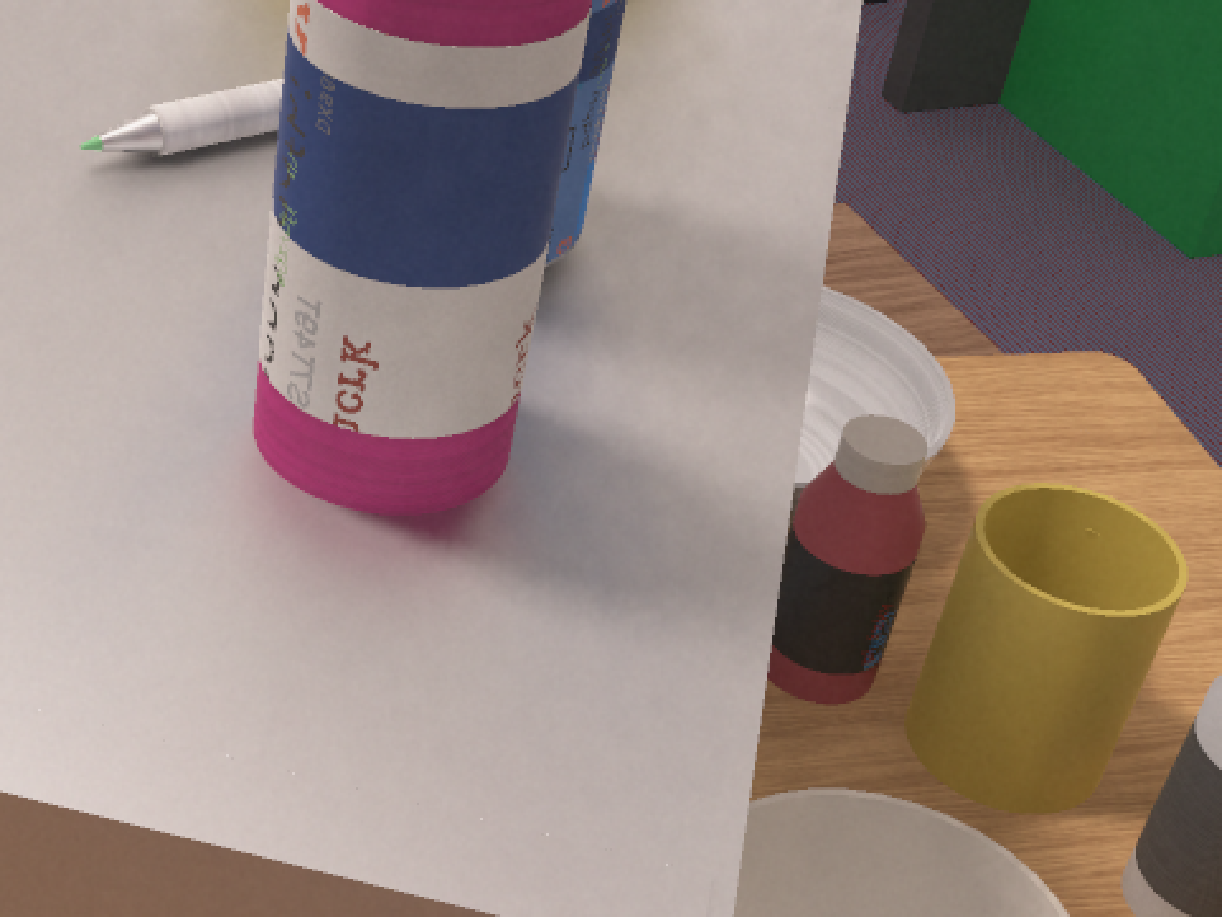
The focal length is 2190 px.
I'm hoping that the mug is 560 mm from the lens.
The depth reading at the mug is 741 mm.
